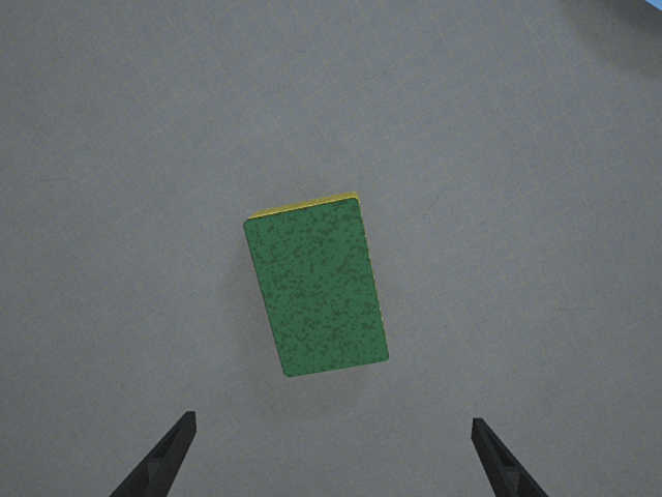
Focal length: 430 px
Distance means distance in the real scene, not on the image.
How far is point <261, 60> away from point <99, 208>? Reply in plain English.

~0.131 metres

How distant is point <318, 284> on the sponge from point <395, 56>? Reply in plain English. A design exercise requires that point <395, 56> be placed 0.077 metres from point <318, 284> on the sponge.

Around 0.129 metres.

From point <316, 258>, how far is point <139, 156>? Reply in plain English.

I'd say 0.12 metres.

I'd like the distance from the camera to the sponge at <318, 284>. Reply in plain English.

About 0.239 metres.

